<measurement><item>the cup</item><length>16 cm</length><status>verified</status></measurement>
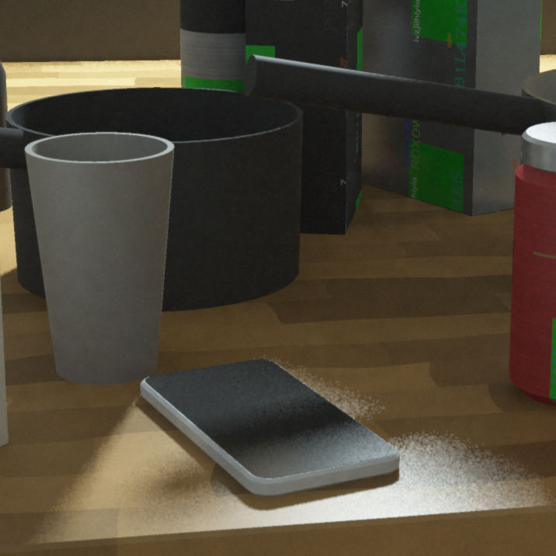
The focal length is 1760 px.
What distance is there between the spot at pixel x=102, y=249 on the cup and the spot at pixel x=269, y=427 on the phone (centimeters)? 15.8 cm
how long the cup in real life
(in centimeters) 16 cm
